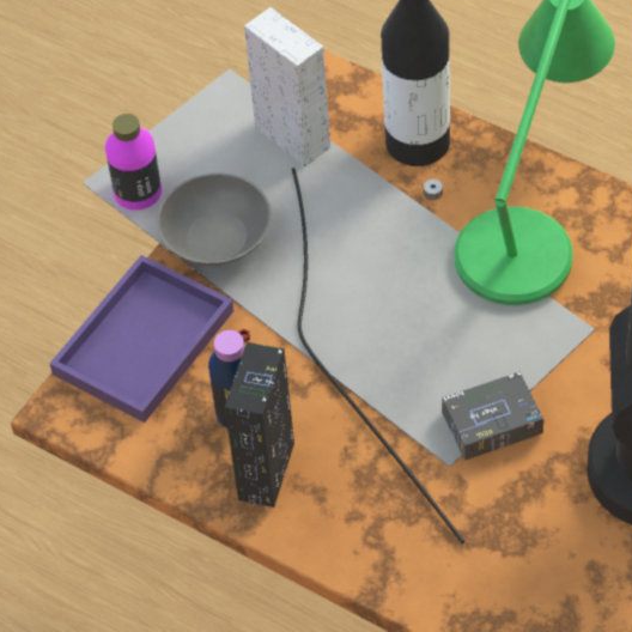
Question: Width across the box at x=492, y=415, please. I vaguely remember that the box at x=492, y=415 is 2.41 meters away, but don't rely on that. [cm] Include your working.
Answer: Distance from the camera ≈ 242.4 cm
Edge pixels: (450, 430), (534, 401)
Apparent size = √((534 - 450)² + (430 - 401)²) = 89 px
Focal length ≈ 2310 px
Physical size = distance from the camera × apparent size / focal length = 242.4 × 89 / 2310 = 9.3 cm
